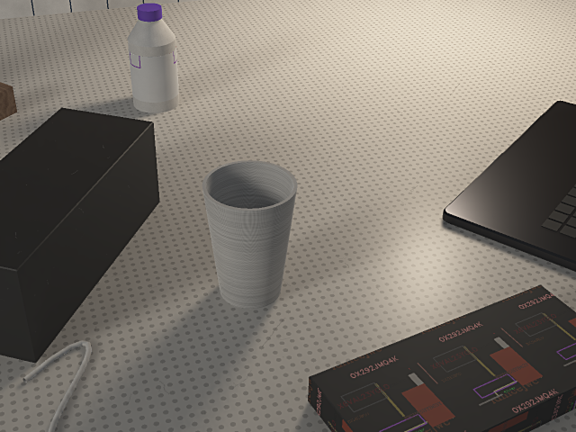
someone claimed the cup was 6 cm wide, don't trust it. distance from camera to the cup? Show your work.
Actual span ≈ 6.7 cm
Edge pixels: (211, 234), (289, 234)
Apparent span = 289 - 211 = 78 px
Focal length ≈ 820 px
Depth = focal length * actual span / apparent span = 820 * 6.7 / 78 = 70.4 cm
